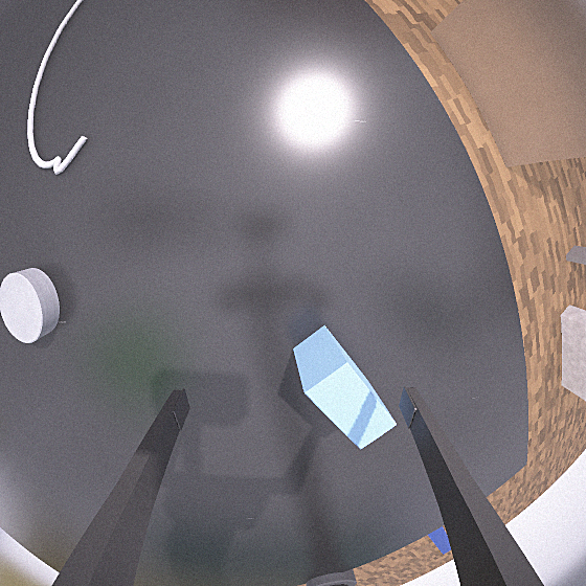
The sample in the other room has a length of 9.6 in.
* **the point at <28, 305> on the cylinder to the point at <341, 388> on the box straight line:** 9.2 in.
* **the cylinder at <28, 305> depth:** 6.1 in.
